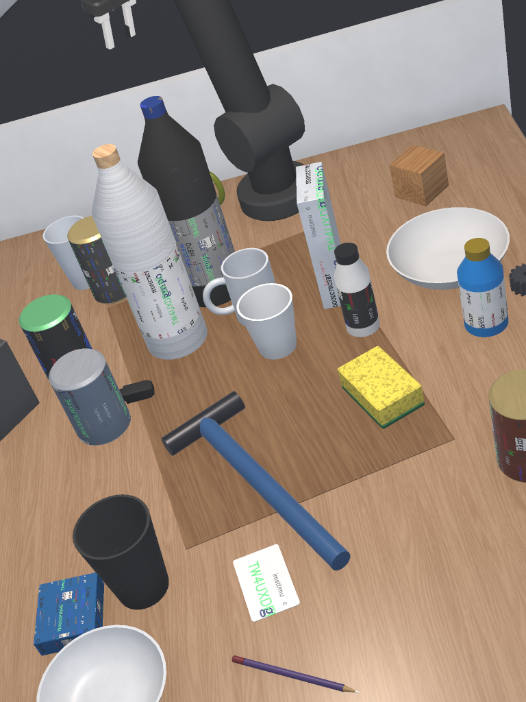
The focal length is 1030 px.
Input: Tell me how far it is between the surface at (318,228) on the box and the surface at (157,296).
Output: 9 inches
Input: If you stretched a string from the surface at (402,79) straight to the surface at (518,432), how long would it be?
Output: 30.8 inches
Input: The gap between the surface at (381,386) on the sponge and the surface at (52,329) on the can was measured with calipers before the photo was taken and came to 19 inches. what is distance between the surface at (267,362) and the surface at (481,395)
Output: 12.4 inches
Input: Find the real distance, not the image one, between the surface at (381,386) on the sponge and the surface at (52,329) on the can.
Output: 19 inches
